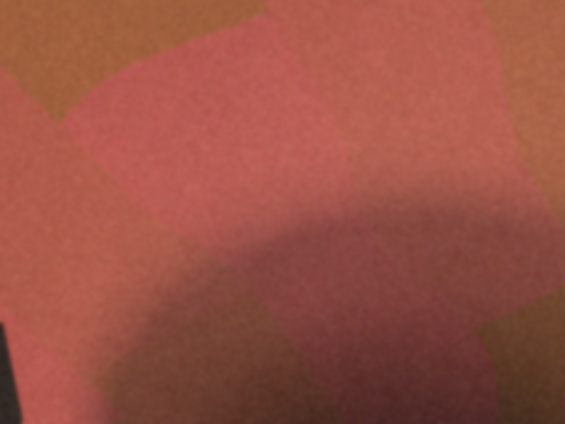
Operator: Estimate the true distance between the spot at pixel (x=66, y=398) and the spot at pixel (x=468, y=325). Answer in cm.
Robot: About 8.8 cm
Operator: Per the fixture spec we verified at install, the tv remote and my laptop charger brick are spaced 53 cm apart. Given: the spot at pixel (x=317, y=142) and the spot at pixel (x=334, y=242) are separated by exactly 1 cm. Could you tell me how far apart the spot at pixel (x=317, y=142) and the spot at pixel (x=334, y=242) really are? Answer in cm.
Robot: 1 cm
